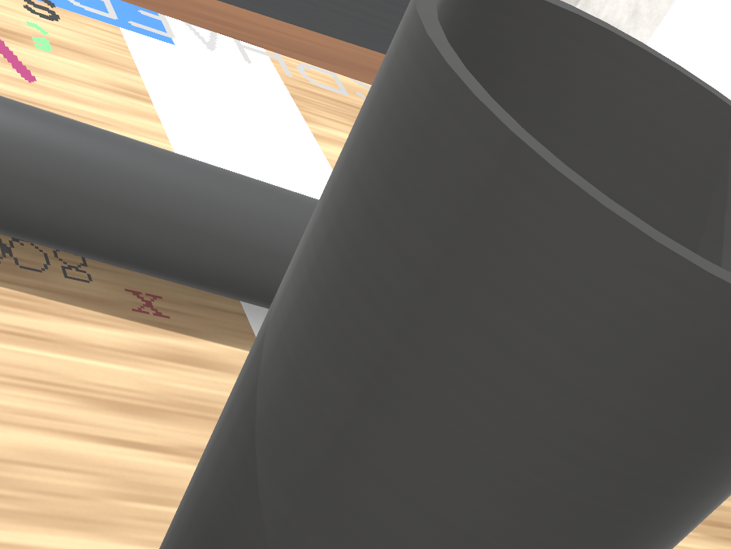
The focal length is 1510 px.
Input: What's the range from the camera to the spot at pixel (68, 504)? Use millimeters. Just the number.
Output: 237
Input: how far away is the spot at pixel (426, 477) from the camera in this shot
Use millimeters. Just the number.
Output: 178
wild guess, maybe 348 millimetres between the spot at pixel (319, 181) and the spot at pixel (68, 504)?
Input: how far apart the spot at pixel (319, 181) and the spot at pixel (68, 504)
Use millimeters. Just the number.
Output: 160
